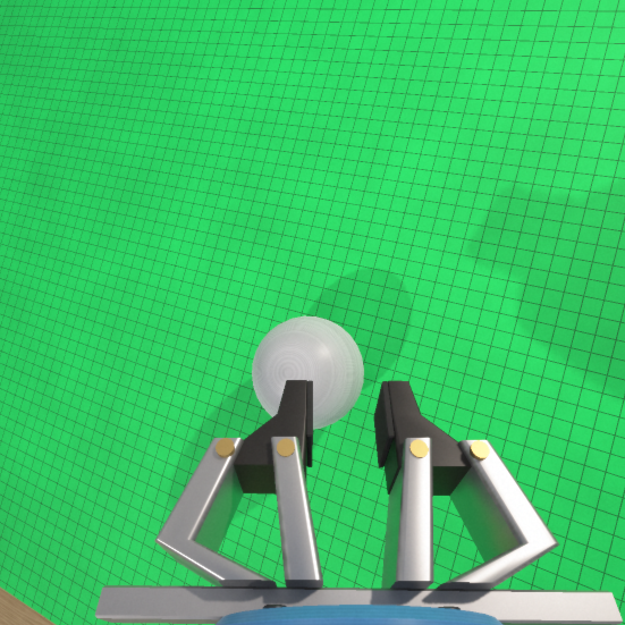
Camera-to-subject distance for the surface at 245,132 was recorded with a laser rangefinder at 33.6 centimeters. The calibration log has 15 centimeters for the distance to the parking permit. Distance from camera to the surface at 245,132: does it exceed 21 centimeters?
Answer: yep
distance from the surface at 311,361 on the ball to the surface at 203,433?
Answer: 13.4 centimeters
